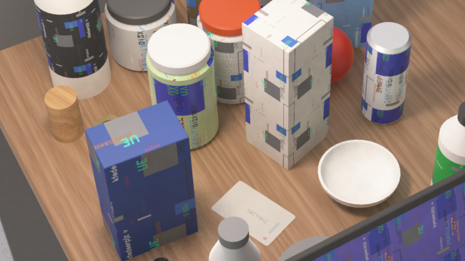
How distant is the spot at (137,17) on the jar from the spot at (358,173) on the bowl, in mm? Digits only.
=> 336
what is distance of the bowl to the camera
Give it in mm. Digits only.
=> 1309
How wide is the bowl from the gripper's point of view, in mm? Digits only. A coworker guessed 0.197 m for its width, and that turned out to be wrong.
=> 96
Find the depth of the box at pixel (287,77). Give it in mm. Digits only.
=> 1198
